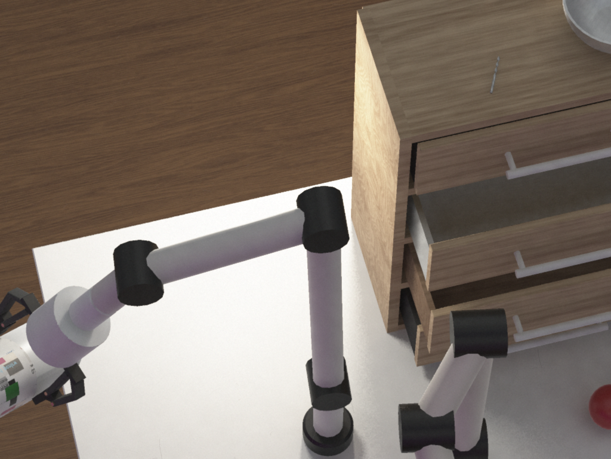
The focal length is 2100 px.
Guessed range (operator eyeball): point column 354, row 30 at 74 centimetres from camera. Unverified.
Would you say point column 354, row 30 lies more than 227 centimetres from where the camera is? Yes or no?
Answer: Yes.
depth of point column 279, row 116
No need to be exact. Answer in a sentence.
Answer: I'd say 425 centimetres.
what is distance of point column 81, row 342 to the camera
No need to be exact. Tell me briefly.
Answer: Approximately 248 centimetres.
